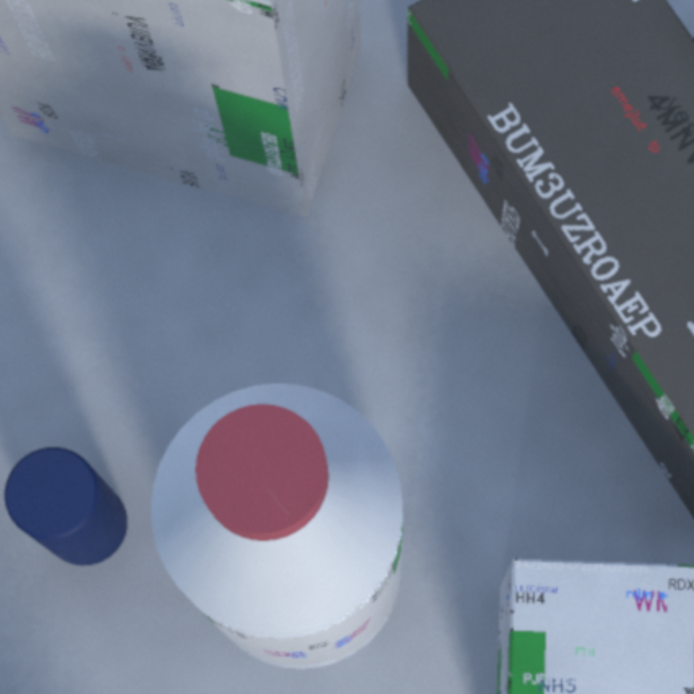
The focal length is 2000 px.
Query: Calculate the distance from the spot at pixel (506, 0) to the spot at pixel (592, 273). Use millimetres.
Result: 91 millimetres
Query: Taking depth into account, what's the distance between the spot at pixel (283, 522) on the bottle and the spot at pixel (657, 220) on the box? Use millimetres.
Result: 194 millimetres
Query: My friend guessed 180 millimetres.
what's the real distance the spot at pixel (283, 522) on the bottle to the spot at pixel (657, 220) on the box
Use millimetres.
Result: 194 millimetres
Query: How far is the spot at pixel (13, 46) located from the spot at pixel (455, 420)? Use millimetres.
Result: 186 millimetres
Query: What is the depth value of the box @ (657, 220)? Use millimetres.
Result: 599 millimetres
